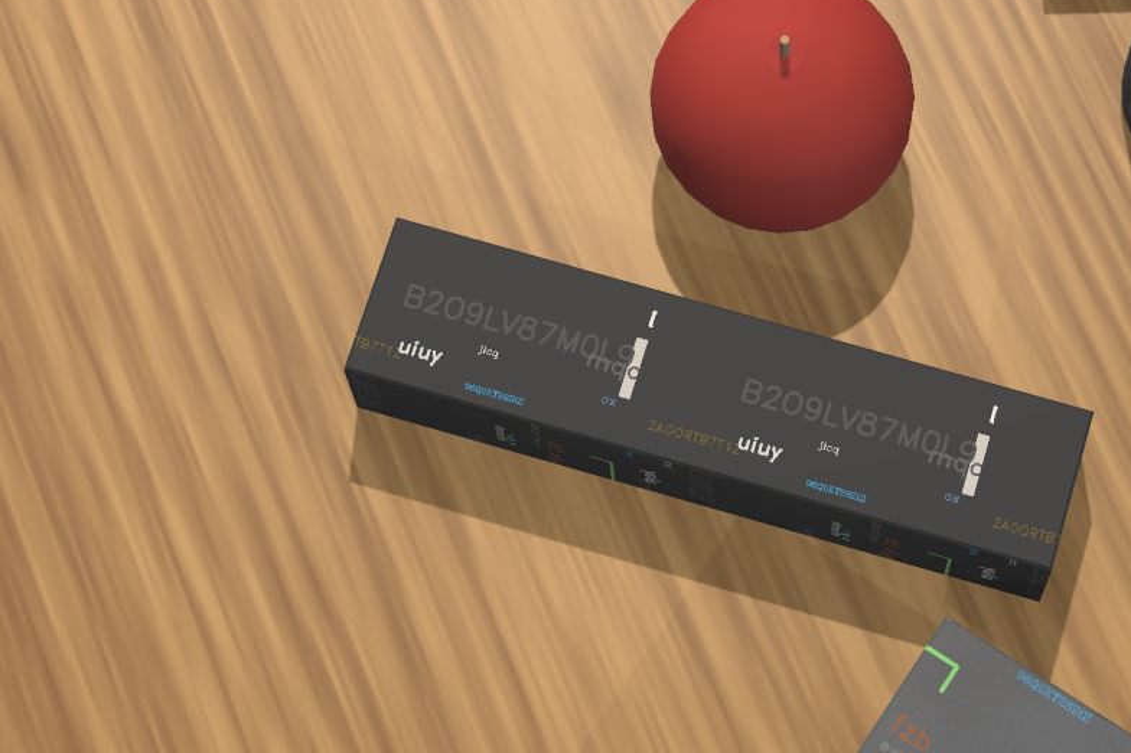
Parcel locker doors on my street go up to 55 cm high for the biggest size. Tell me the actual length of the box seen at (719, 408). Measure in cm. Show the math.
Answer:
Distance ≈ 91.5 cm
Opposite edges: (365, 306), (1068, 507)
Apparent size = √((1068 - 365)² + (507 - 306)²) = 731 px
Focal length ≈ 3350 px
Actual size = distance · apparent size / focal length = 91.5 · 731 / 3350 = 20.0 cm
